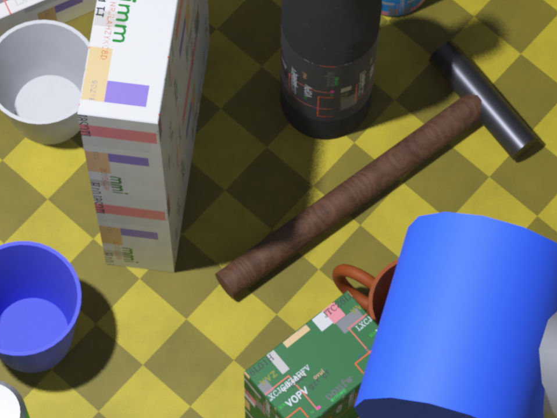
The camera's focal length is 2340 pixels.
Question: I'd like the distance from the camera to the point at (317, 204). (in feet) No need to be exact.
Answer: 6 ft

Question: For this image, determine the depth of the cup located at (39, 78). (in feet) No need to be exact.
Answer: 6 ft

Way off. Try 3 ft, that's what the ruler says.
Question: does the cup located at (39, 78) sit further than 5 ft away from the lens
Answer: No

